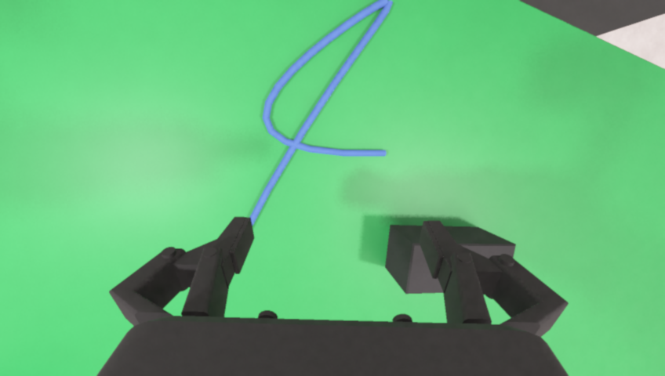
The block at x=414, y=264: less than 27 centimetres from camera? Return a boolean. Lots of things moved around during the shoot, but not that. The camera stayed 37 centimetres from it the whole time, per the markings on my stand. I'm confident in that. False
